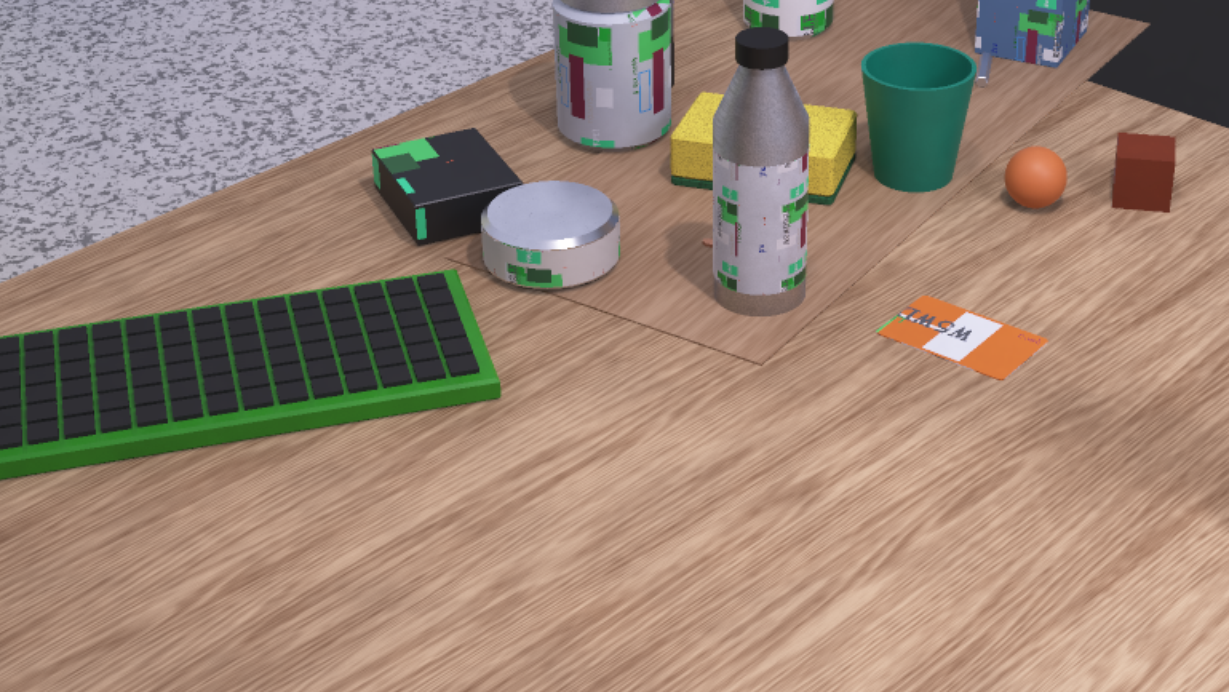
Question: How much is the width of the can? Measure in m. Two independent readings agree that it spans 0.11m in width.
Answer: 0.11

